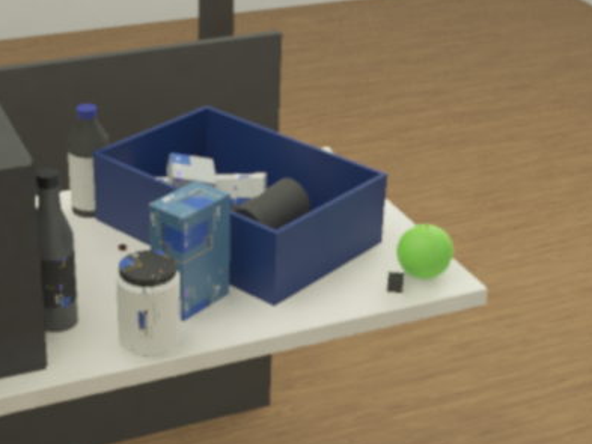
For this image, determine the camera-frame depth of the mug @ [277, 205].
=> The depth is 1.86 m.
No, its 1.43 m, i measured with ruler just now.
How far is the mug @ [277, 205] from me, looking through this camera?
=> I'll go with the given 1.43 m.
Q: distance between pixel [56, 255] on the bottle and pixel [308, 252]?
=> Straight line: 0.29 m.
